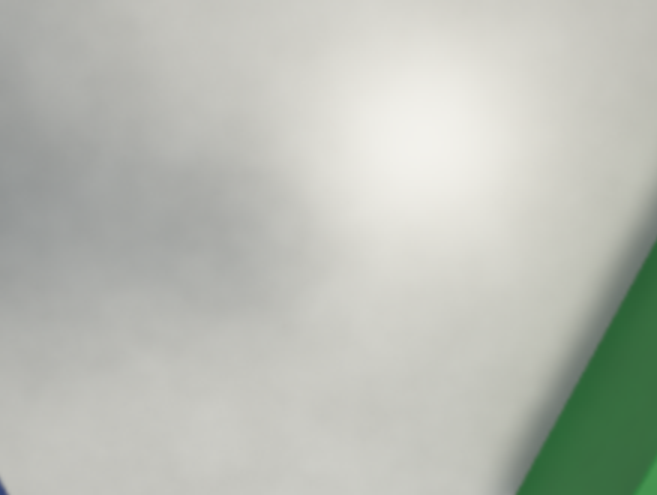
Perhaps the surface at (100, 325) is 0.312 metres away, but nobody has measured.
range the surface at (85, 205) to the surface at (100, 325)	0.049 metres
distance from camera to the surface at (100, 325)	0.363 metres
